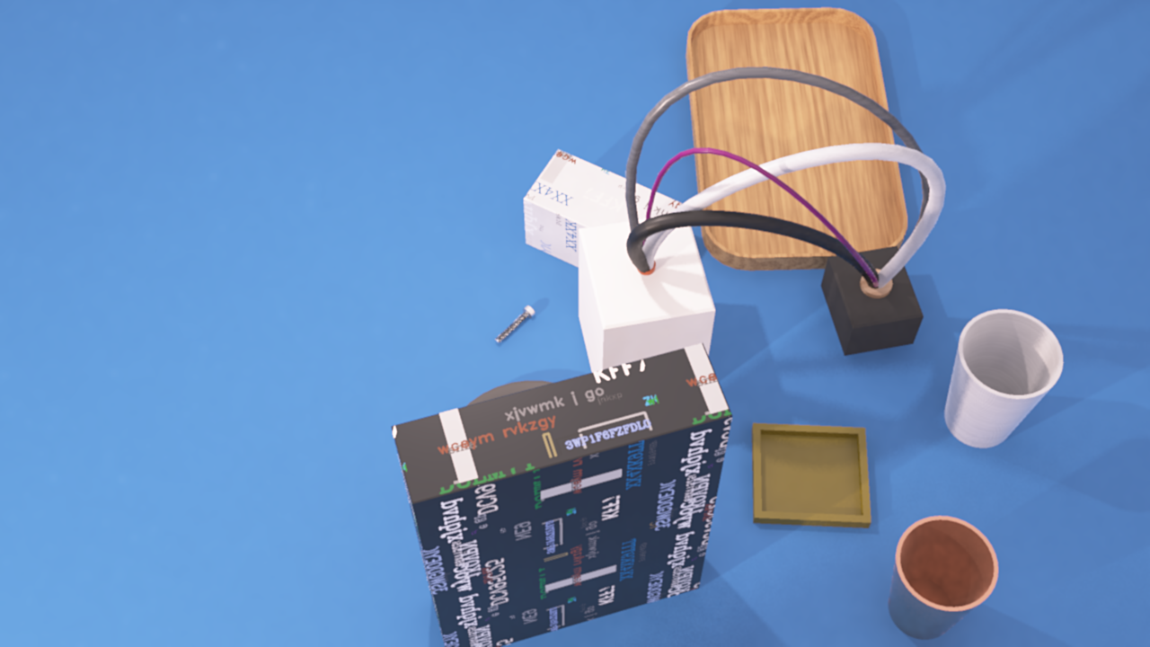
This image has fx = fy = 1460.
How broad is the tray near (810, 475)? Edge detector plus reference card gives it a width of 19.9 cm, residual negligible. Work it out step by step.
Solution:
Actual size = 19.9 cm (from the question)
No estimate is needed, so the answer is 19.9 cm.
